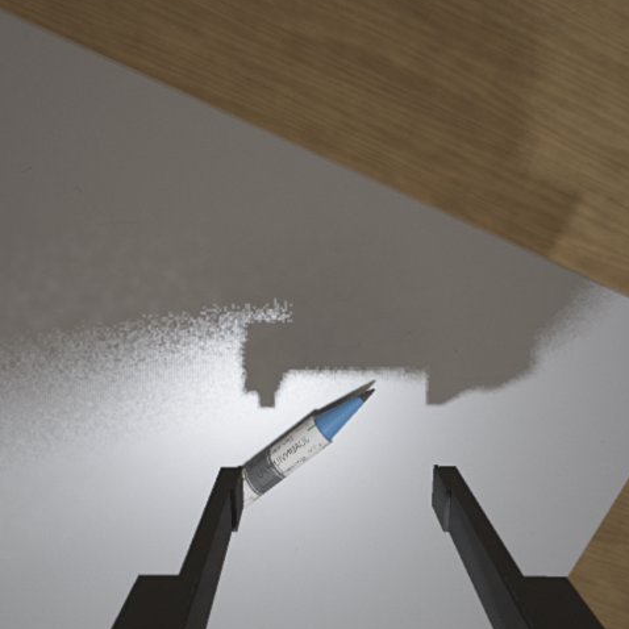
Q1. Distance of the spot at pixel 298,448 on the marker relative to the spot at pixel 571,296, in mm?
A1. roughly 182 mm

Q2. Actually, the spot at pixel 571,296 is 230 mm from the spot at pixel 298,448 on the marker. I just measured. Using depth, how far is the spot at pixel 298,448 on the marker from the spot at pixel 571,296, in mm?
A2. 230 mm

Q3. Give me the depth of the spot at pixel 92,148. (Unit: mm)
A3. roughly 262 mm

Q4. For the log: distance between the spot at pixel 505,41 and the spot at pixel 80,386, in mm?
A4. roughly 1256 mm

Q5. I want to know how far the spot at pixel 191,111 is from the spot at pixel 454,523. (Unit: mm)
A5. roughly 287 mm

